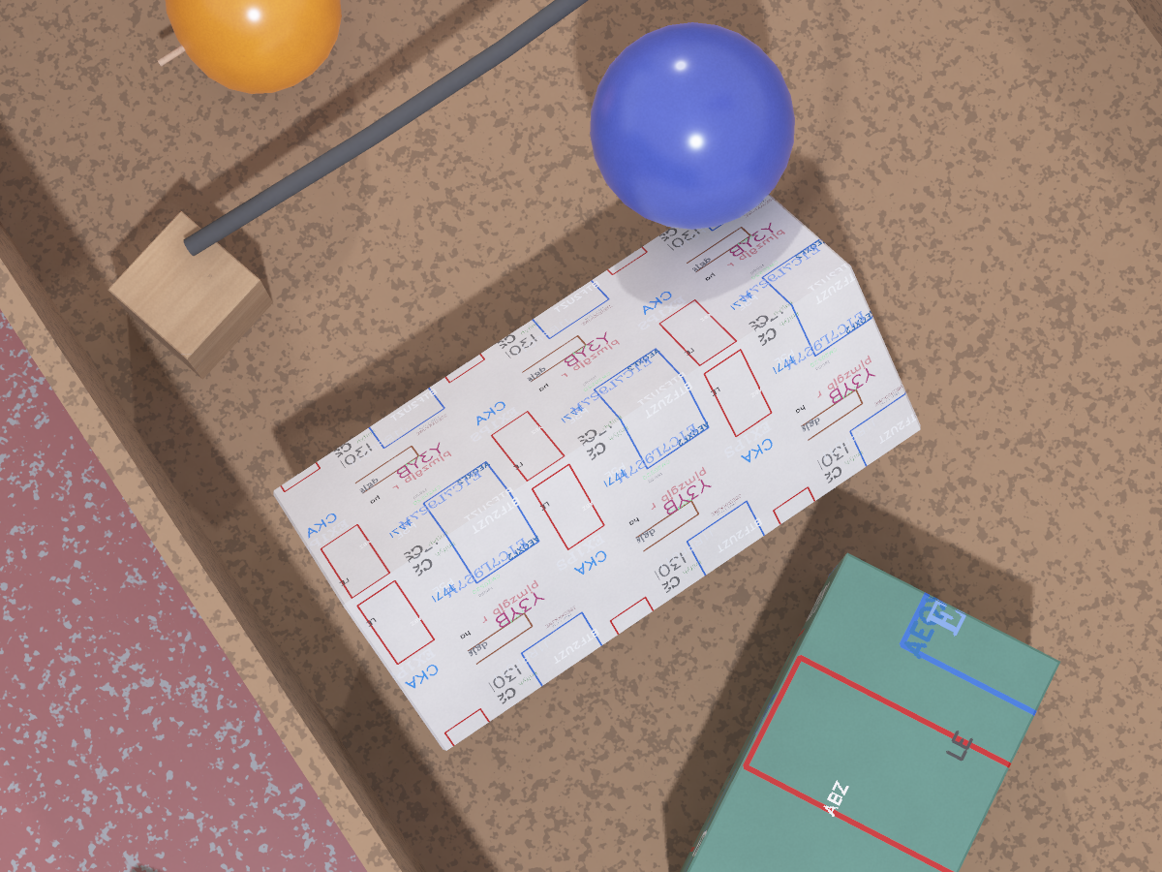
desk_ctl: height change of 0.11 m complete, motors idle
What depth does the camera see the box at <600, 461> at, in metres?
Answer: 0.792 m
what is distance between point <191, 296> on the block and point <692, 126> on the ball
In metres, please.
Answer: 0.189 m
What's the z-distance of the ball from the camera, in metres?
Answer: 0.789 m
